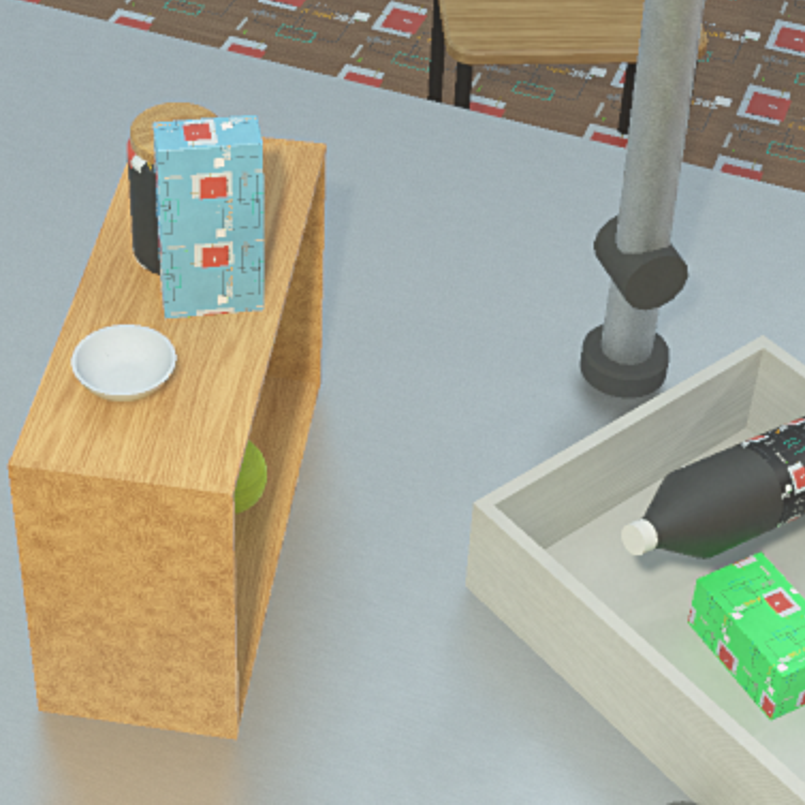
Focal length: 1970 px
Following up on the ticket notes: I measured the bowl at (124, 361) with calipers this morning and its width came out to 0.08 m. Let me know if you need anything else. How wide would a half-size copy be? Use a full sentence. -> It works out to 0.04 m.
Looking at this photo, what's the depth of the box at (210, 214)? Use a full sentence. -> In camera coordinates, the box at (210, 214) has a depth of 1.58 m.
